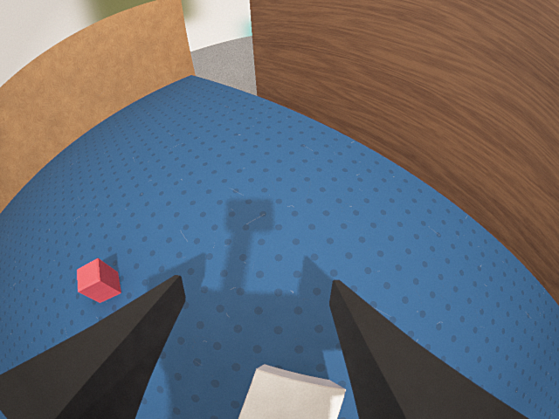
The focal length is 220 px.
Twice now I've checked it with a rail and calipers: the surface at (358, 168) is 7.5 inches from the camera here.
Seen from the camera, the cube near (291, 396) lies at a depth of 2.5 inches.
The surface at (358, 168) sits 7.5 inches from the camera.
